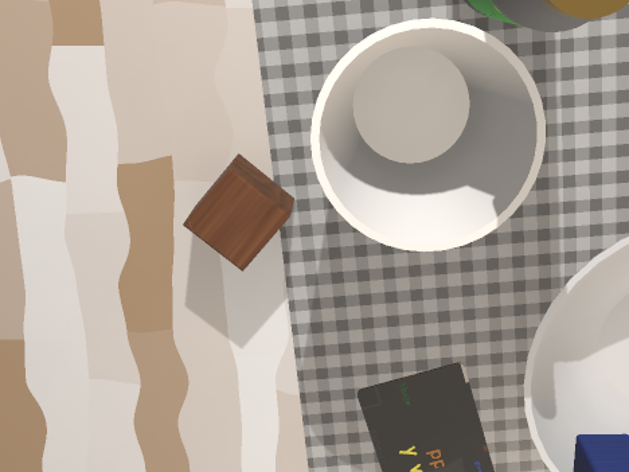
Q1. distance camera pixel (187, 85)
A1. 371 mm

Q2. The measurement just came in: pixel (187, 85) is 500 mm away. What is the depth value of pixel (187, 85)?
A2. 500 mm

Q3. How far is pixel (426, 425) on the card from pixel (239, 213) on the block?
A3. 198 mm

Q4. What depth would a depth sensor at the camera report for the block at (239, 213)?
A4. 476 mm

